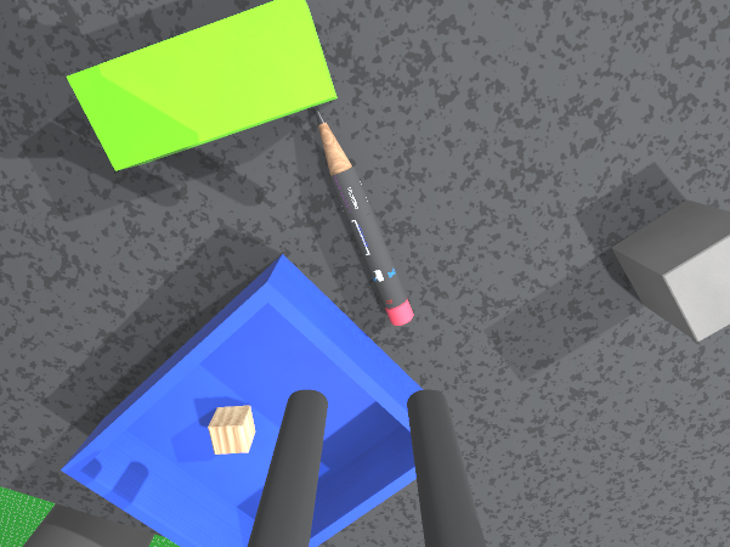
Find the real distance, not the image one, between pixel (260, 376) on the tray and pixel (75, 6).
I get 21.3 centimetres.
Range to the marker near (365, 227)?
Somewhere near 22.7 centimetres.
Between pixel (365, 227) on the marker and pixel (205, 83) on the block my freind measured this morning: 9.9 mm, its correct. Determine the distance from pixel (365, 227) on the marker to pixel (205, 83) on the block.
It looks closer to 9.9 centimetres, so I'd double-check that 9.9 mm.
